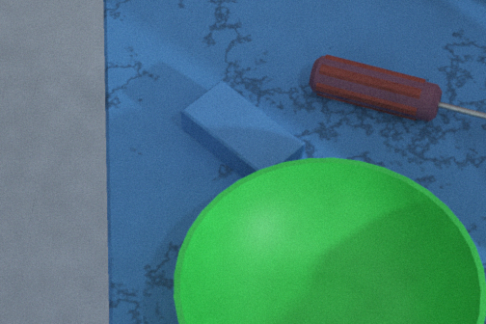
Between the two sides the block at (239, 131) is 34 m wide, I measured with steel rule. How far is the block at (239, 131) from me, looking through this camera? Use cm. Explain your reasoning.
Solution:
34 m can't be right, so I'll go by the picture.
Real span ≈ 3.4 cm
Opposite edges: (222, 160), (261, 110)
Span in the image = √((261 - 222)² + (160 - 110)²) = 63 px
Focal length ≈ 1380 px
Distance from the camera = focal length · real span / span in the image = 1380 · 3.4 / 63 = 74.5 cm
